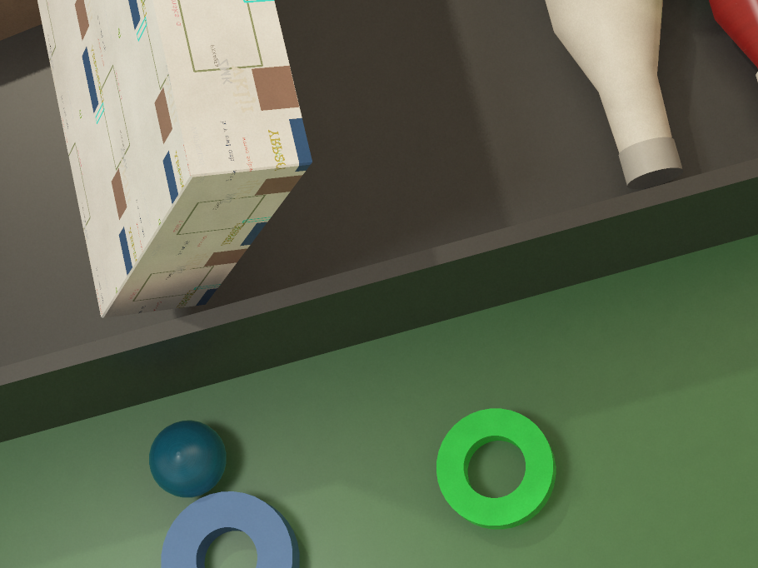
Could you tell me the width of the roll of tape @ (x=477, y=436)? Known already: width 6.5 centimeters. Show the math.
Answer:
Actual size ≈ 6.5 cm (your figure)
Answer: 6.5 cm
